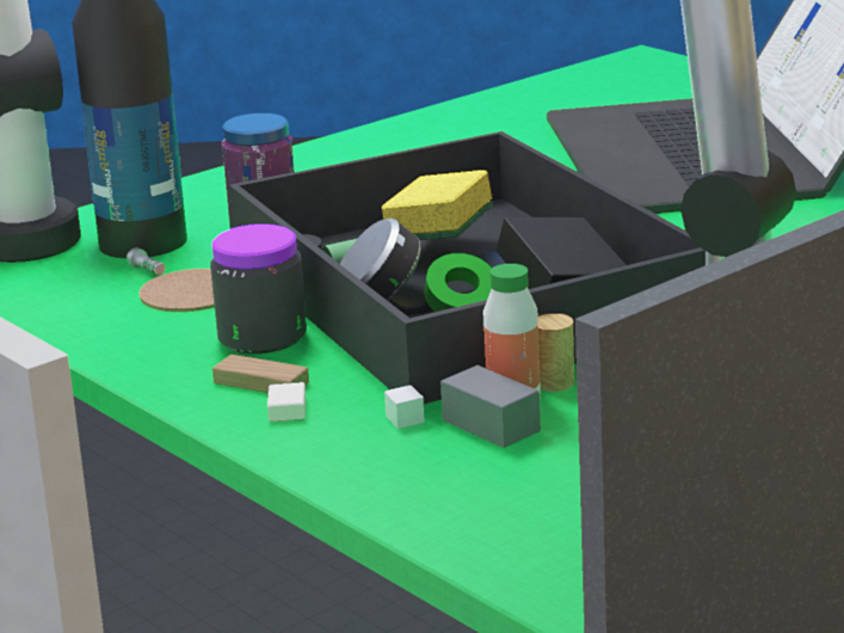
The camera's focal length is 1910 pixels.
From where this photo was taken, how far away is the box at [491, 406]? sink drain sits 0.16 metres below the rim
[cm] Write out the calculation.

True span ≈ 5.0 cm
Edge pixels: (478, 434), (502, 376)
Apparent span = √((502 - 478)² + (434 - 376)²) = 63 px
Depth = focal length × true span / apparent span = 1910 × 5.0 / 63 = 151.6 cm
